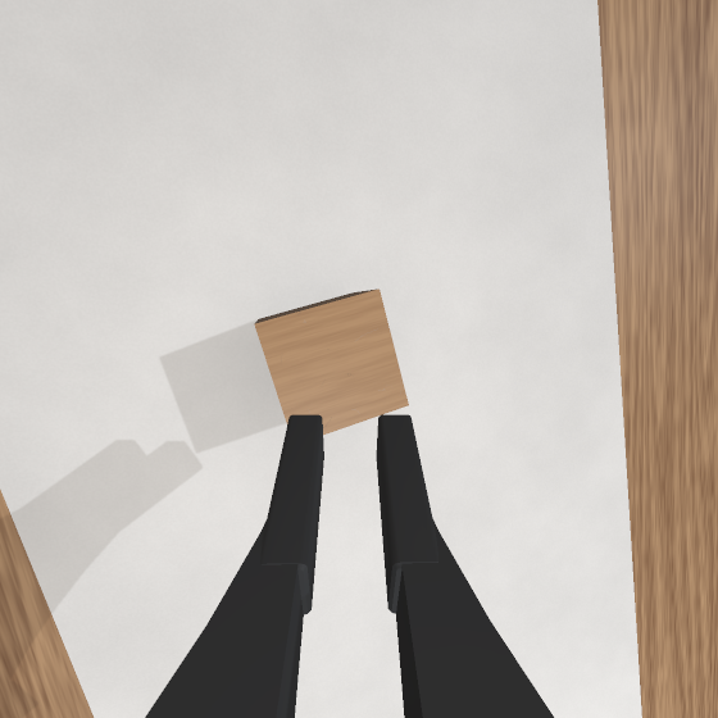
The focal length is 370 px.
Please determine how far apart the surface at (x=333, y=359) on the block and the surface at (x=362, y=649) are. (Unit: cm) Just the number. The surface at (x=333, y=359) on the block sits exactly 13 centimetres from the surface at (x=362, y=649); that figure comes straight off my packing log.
13
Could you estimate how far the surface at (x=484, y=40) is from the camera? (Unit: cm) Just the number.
12.8
